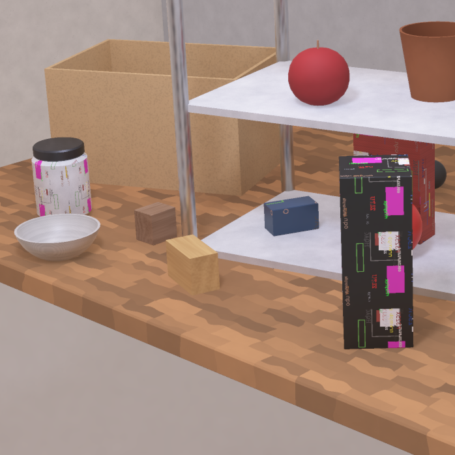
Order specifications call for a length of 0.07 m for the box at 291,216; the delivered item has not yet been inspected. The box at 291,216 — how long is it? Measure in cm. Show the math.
Depth ~ 180.8 cm
Endpoints: (265, 220), (318, 211)
Apparent size = sqrt((318 - 265)**2 + (220 - 211)**2) = 54 px
Focal length ~ 1390 px
True size = depth * apparent size / focal length = 180.8 * 54 / 1390 = 7.0 cm
